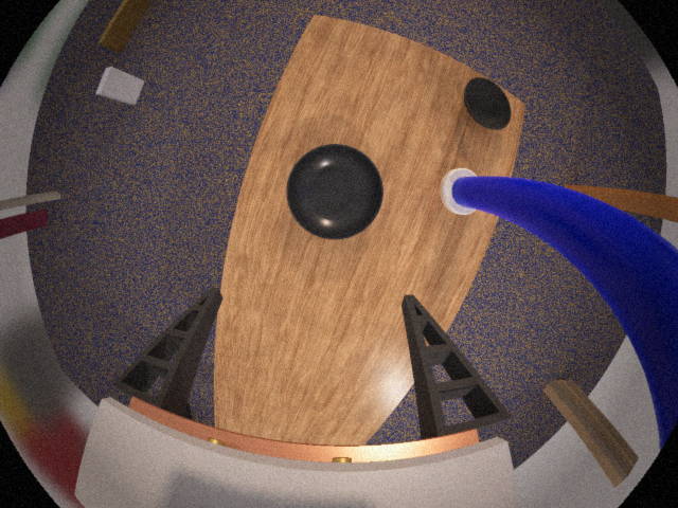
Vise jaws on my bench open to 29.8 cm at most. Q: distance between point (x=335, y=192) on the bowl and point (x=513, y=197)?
It's about 29.1 cm.
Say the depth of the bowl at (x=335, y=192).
41.1 cm, roughly.
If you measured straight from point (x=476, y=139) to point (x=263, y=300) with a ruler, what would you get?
It comes to 55.5 cm.
